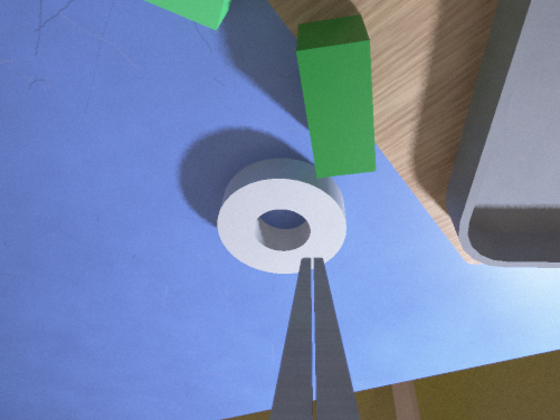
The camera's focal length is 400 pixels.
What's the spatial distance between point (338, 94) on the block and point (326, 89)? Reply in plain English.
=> They're about 0.2 inches apart.
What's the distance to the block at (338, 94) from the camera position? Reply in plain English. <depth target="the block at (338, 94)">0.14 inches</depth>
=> About 6.1 inches, going by the photo. Is 0.14 inches a typo?
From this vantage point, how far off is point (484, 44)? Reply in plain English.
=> Roughly 6.7 inches.
